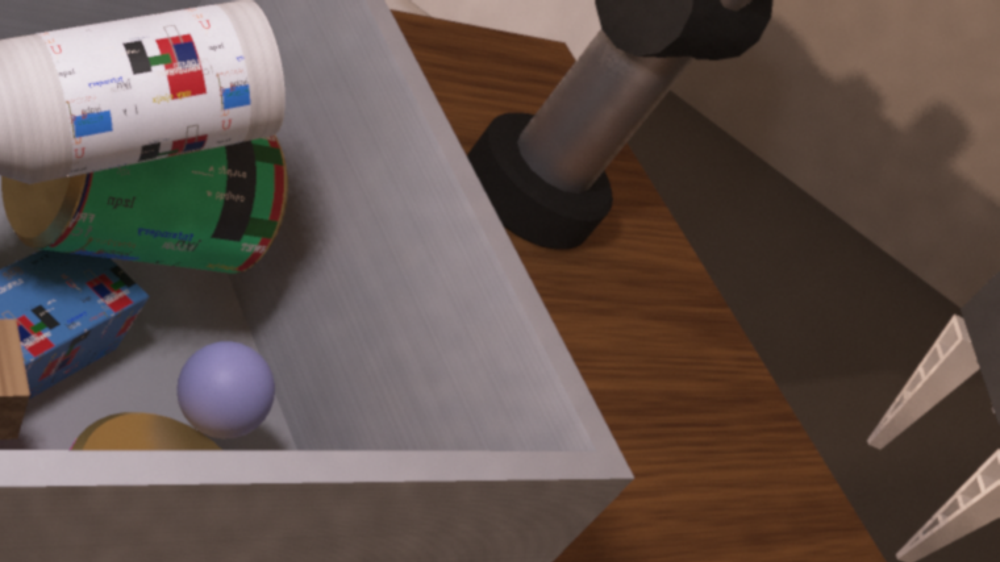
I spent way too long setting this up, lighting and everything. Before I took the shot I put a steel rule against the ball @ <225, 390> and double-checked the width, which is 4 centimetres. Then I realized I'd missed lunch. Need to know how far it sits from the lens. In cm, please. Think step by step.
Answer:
True span ≈ 4.0 cm (as stated)
Edges: (176, 389), (274, 389)
Span in the image = 274 − 176 = 98 px
Focal length ≈ 1660 px
Depth = focal length × true span ÷ span in the image = 1660 × 4.0 ÷ 98 = 67.8 cm
